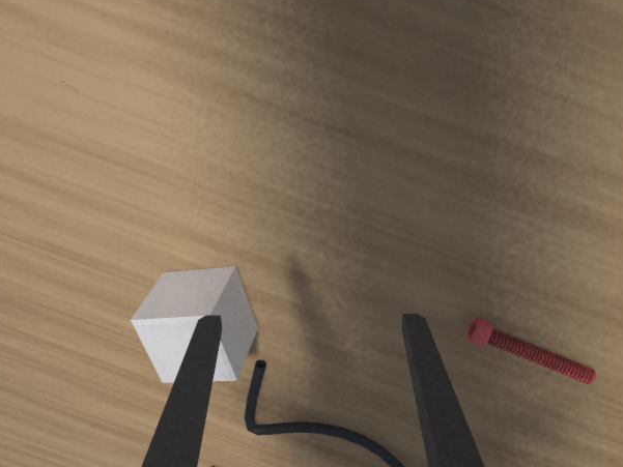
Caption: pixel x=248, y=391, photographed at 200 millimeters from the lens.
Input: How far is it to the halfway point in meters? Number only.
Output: 0.1
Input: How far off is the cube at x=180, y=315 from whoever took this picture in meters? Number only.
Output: 0.153
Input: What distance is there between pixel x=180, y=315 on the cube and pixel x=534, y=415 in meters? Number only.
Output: 0.116
